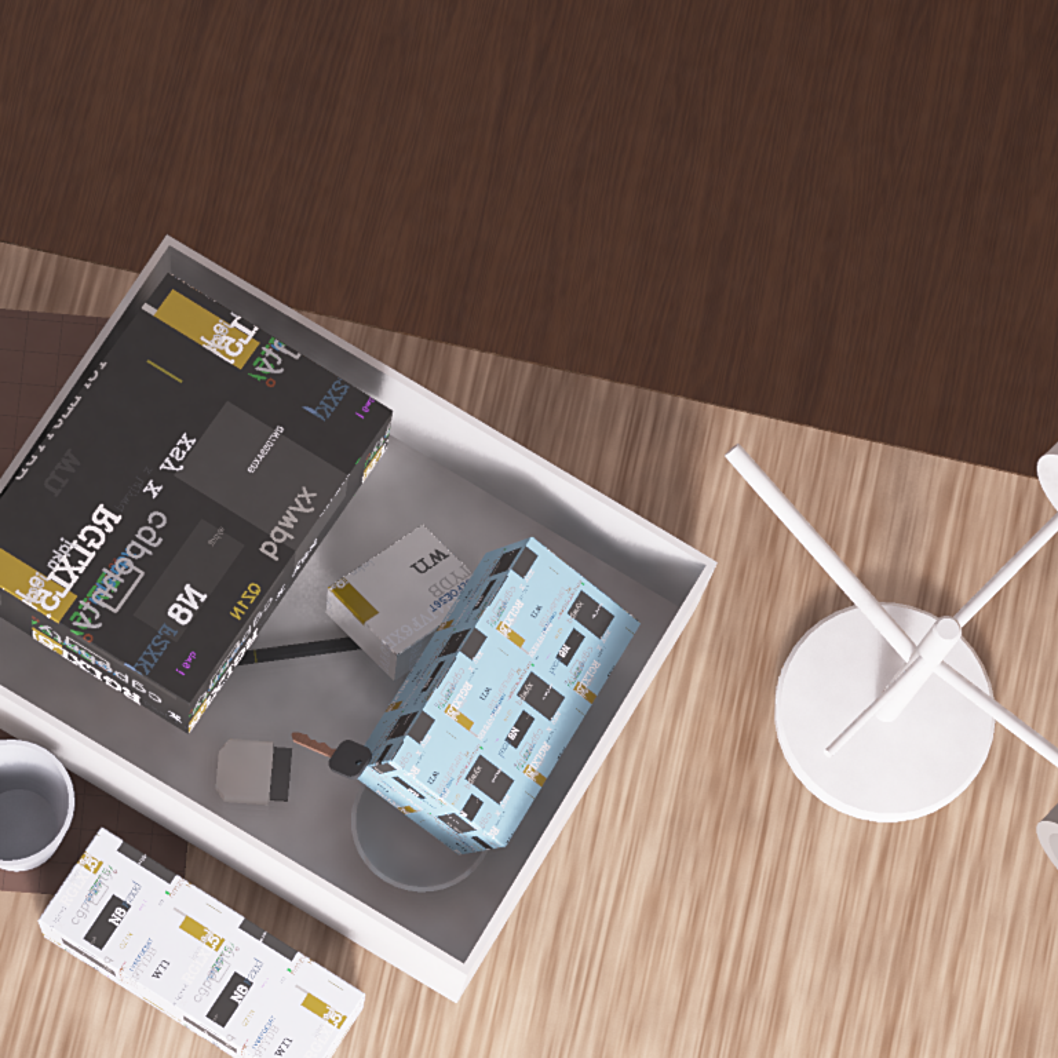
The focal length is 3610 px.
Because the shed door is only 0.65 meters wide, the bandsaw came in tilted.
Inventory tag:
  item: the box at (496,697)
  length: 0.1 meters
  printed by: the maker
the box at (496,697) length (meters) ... 0.1
